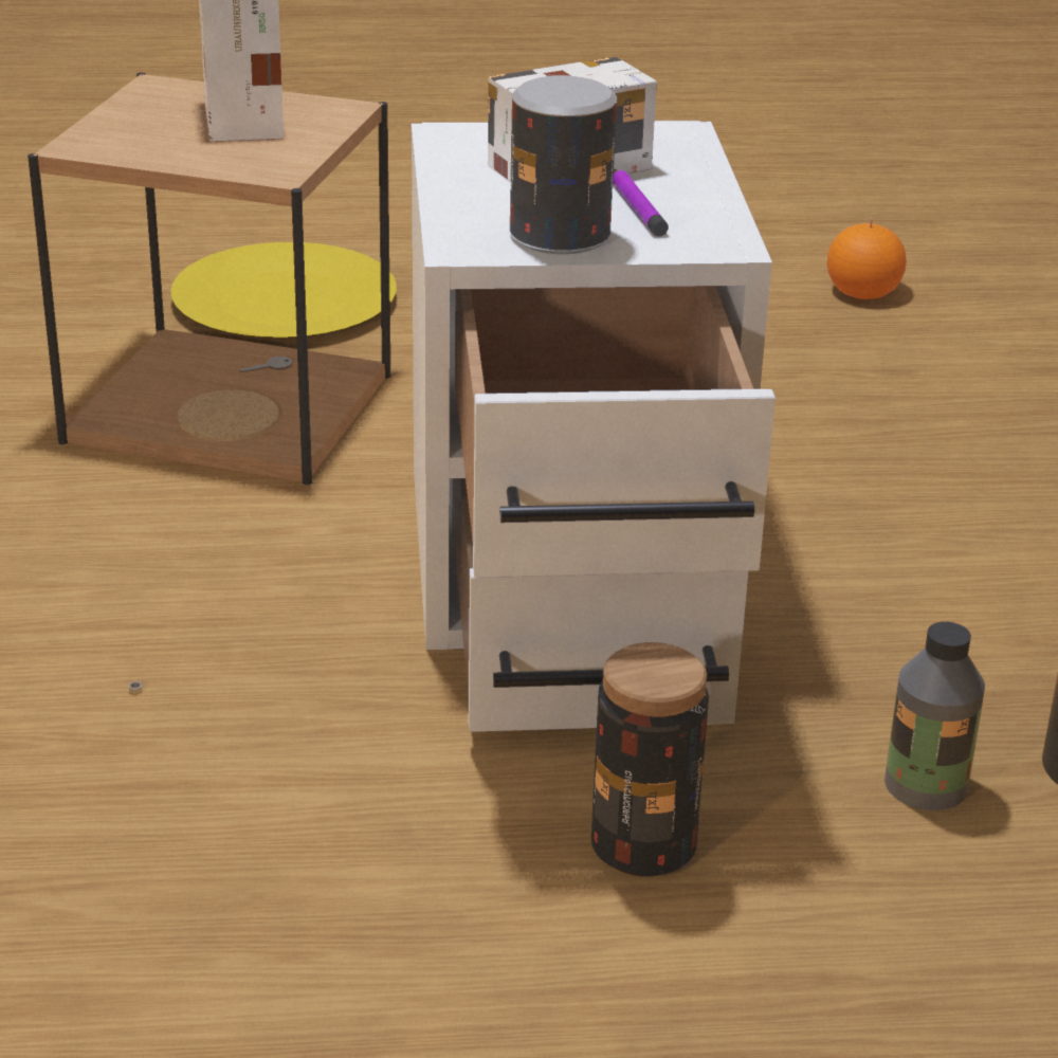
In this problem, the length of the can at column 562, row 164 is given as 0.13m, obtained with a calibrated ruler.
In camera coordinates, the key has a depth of 2.1m.
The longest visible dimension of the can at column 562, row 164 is 0.13m.
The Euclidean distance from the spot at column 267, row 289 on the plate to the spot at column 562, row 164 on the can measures 0.82m.
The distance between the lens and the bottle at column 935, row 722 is 1.51m.
